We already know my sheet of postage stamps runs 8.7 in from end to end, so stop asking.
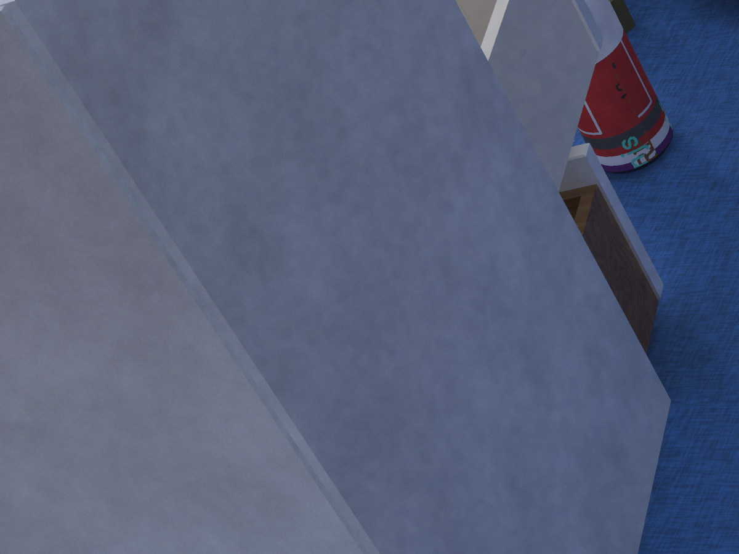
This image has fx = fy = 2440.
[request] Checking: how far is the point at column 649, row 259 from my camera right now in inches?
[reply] The camera is 55.3 in from the point at column 649, row 259.
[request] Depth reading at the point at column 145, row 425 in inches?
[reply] Maybe 39.7 in.
